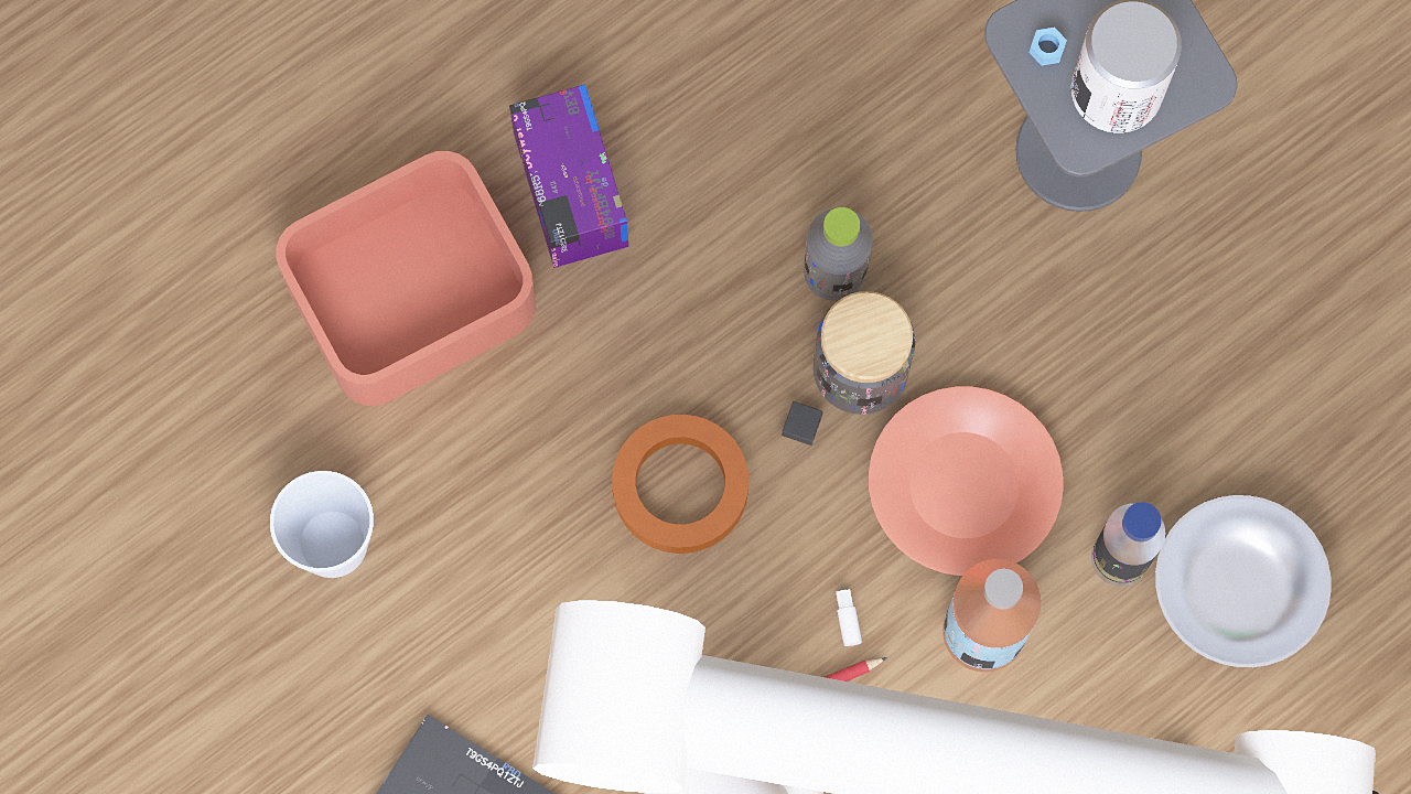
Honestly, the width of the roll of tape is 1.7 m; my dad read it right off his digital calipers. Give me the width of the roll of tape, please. Roughly 0.1 m. The 1.7 m figure must have the wrong number or unit.
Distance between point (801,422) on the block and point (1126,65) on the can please Approx. 0.5 m
